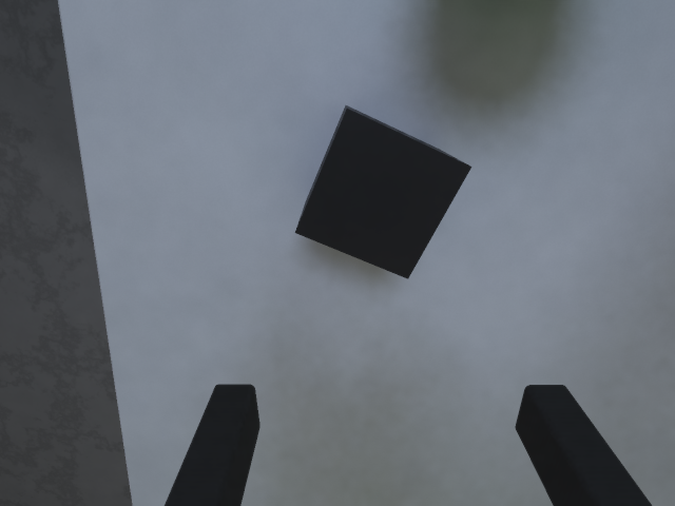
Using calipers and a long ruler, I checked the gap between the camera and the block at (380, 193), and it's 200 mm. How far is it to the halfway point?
100 mm

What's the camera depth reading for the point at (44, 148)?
approximately 1115 mm

